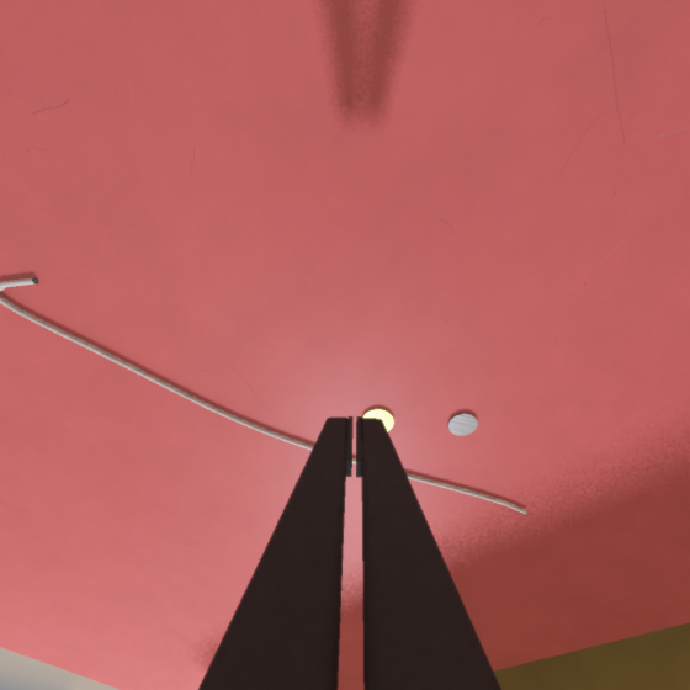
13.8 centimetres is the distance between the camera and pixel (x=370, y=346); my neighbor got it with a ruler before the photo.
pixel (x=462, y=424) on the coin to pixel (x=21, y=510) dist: 31.3 centimetres.
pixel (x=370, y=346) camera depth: 13.8 centimetres.
